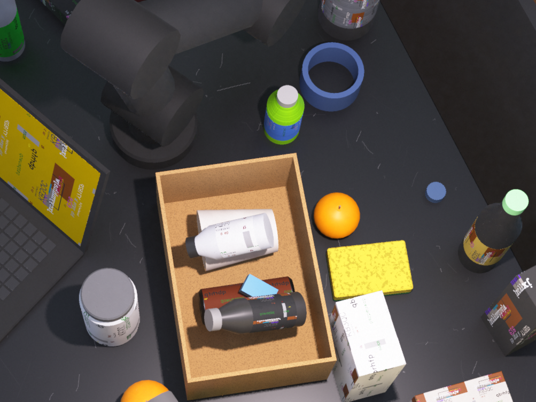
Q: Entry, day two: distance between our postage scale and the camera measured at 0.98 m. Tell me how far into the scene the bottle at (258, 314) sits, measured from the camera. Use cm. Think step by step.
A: True size ≈ 4.7 cm
Edge pixels: (253, 297), (257, 331)
Apparent size = √((257 − 253)² + (331 − 297)²) = 34 px
Focal length ≈ 1290 px
Depth = focal length × true size / apparent size = 1290 × 4.7 / 34 = 178.3 cm
